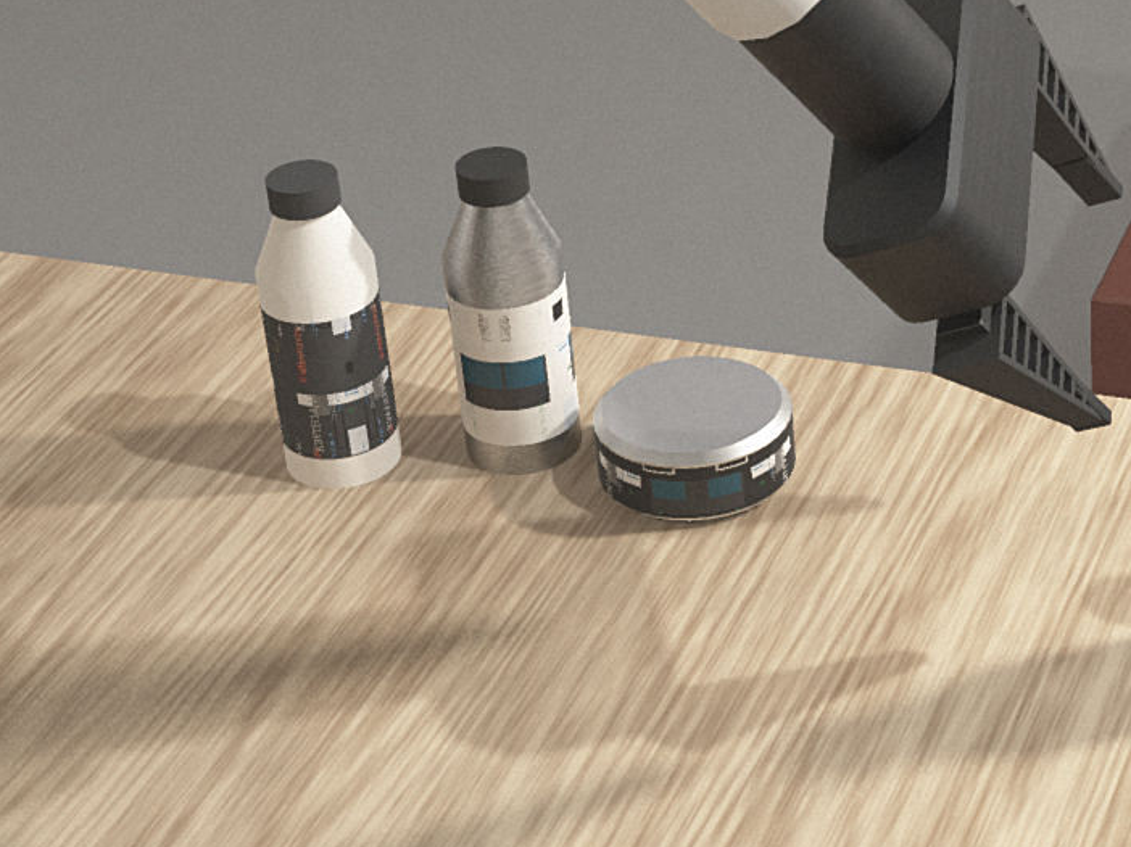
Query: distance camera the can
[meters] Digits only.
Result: 1.25
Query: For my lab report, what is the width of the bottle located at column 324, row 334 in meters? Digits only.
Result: 0.05
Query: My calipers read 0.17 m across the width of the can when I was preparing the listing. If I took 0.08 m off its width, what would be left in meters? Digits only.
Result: 0.09
